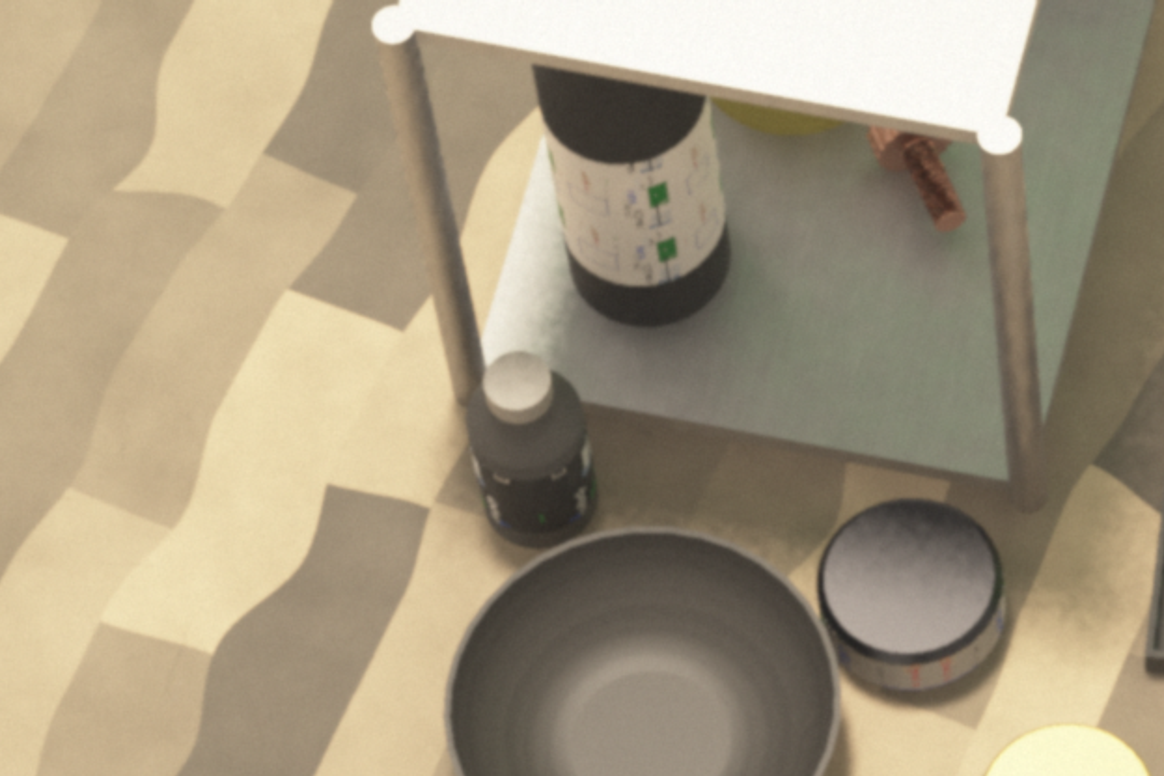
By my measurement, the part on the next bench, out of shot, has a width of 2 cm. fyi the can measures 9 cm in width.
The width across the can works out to 9 cm.
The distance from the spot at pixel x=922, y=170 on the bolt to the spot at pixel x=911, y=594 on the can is 23 cm.
